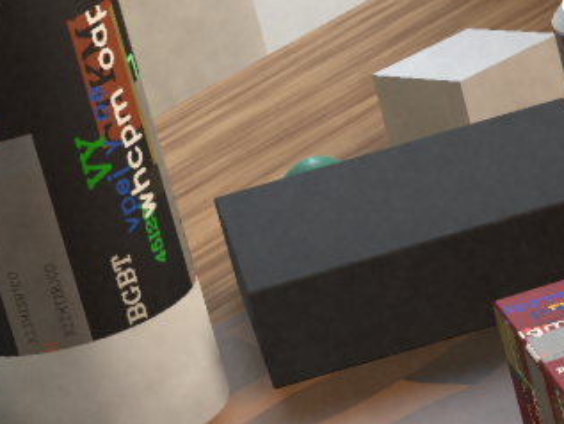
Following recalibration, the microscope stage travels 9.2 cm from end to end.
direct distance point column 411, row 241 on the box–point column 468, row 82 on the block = 17.6 cm
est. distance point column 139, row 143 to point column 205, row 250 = 19.7 cm
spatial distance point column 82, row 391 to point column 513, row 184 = 16 cm
